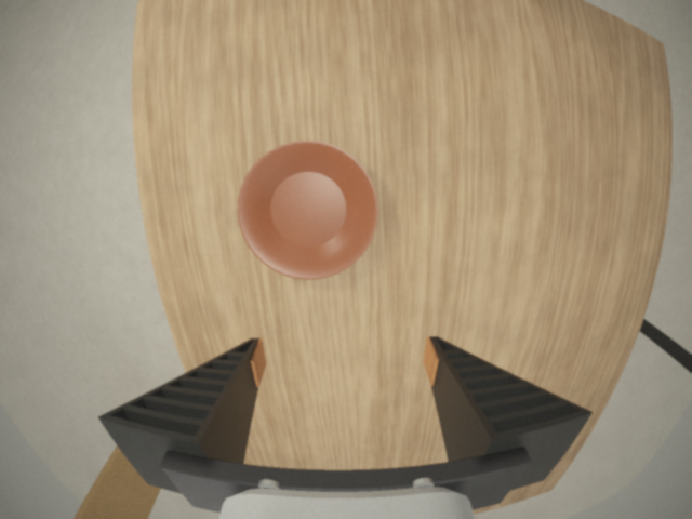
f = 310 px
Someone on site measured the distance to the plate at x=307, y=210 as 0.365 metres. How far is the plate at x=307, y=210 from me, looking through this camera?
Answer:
0.365 metres.
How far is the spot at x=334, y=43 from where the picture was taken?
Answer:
Roughly 0.304 metres.
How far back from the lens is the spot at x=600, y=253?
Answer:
Roughly 0.39 metres.
